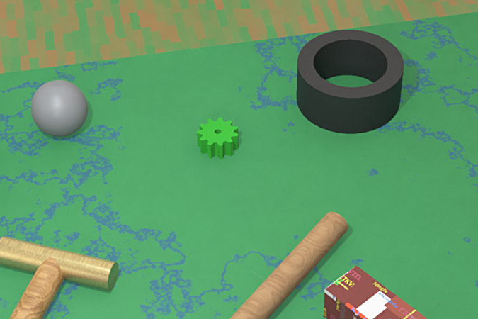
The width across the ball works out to 0.05 m.
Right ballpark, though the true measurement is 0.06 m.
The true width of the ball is 0.06 m.
